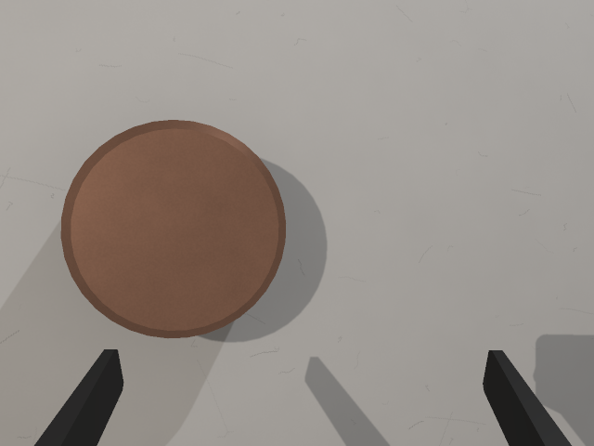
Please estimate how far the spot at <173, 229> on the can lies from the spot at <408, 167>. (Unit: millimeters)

~125 mm

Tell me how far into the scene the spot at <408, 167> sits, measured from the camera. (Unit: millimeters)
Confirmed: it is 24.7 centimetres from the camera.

According to the information above, 247 mm.

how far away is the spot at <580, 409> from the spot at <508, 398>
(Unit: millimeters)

I get 210 mm.

